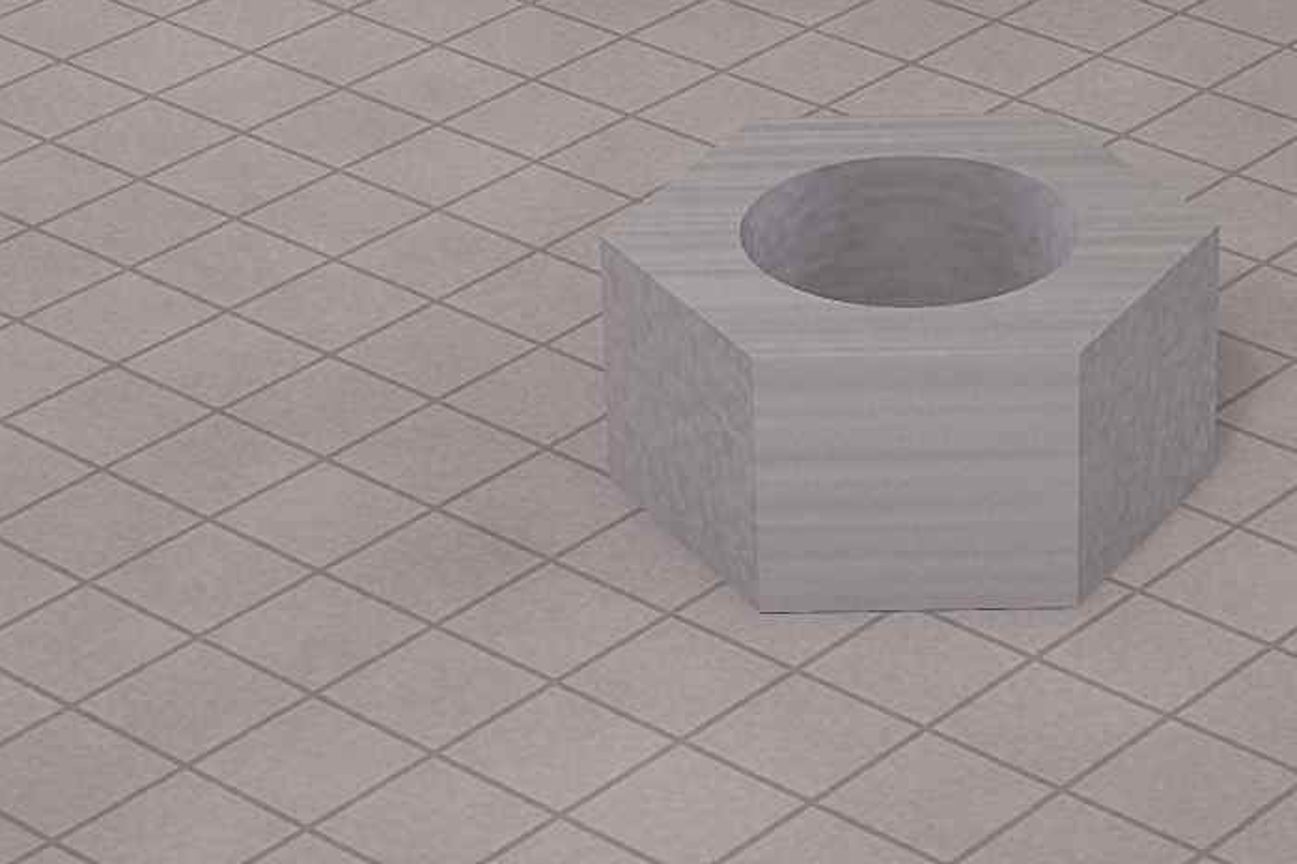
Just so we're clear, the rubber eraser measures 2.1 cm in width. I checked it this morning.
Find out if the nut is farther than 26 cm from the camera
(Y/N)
Y
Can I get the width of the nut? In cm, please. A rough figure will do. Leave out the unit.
4
